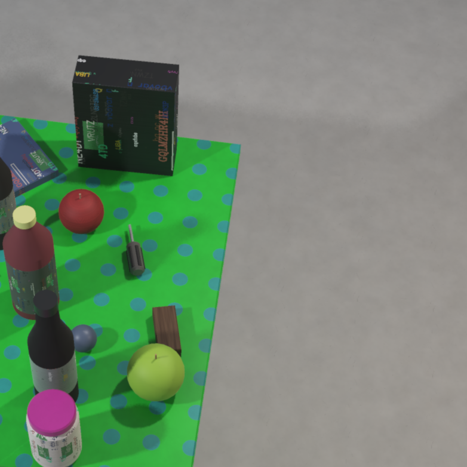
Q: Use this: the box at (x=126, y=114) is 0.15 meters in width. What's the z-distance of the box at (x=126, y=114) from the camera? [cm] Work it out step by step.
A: Physical size ≈ 15.0 cm (as stated)
Edges: (74, 110), (177, 120)
Size in the image = √((177 − 74)² + (120 − 110)²) = 103 px
Focal length ≈ 1170 px
Depth = focal length × physical size / size in the image = 1170 × 15.0 / 103 = 170.4 cm
